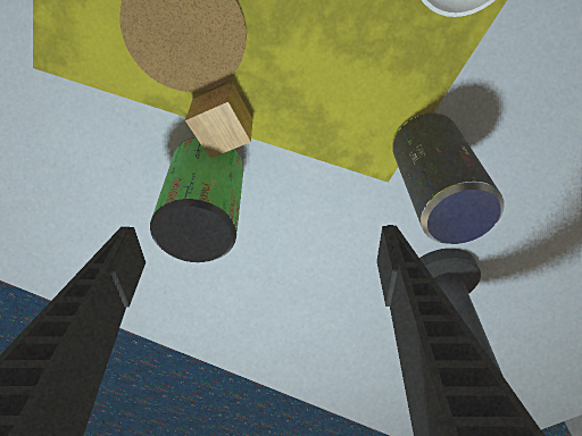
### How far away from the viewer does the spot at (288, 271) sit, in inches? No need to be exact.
22 in

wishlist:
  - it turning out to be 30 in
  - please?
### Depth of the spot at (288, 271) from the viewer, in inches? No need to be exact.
22 in

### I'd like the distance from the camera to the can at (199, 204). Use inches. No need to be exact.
14 in

